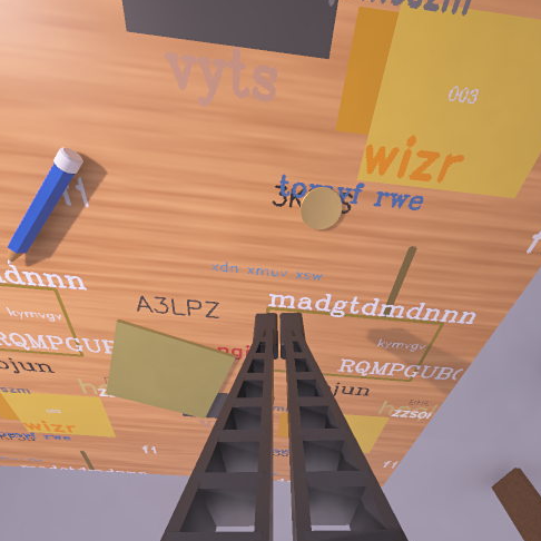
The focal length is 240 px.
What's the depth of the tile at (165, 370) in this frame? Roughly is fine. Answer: 8 inches
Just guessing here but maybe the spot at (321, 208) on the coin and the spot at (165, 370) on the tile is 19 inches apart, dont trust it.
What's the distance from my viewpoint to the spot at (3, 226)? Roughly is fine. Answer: 6 inches
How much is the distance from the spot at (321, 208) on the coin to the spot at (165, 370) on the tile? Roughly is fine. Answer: 7 inches
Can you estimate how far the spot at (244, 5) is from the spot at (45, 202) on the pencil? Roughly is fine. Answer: 5 inches
